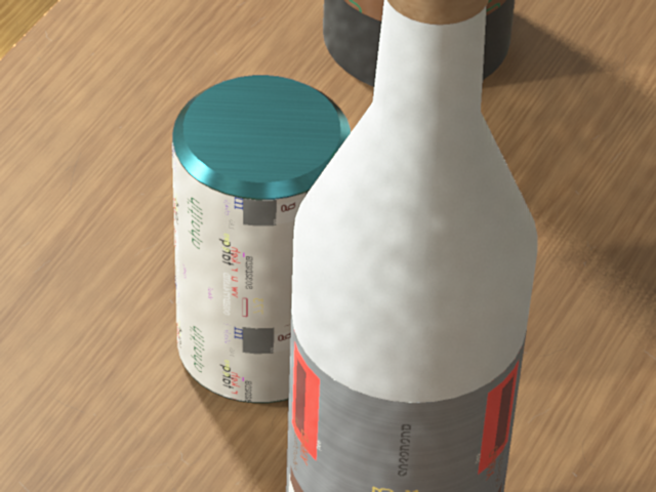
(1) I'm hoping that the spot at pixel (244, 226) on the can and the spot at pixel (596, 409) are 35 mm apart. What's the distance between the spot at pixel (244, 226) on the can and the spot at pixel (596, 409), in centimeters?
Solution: 17.4
